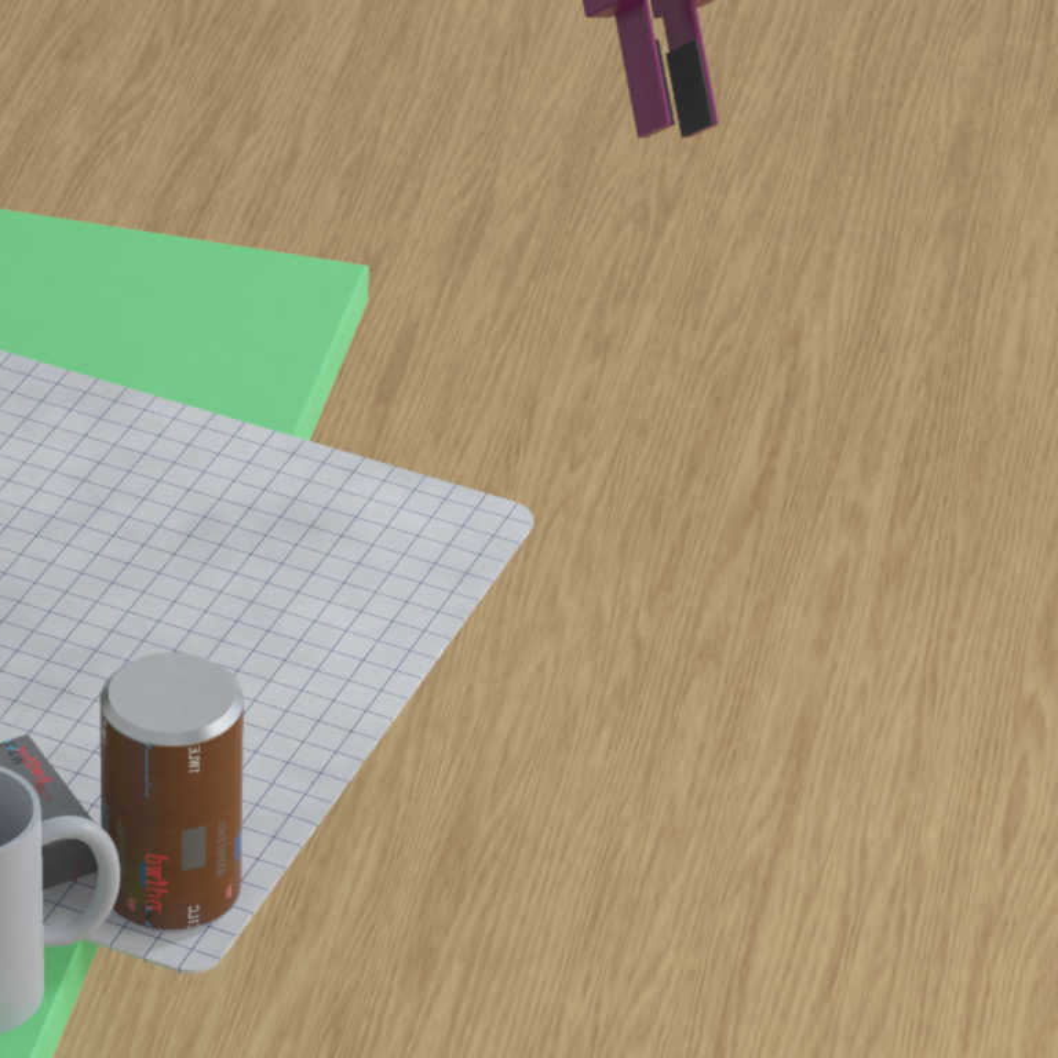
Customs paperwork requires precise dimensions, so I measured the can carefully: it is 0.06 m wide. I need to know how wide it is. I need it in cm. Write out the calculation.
Physical size = 6.0 cm (your figure)
No estimate is needed, so the answer is 6.0 cm.
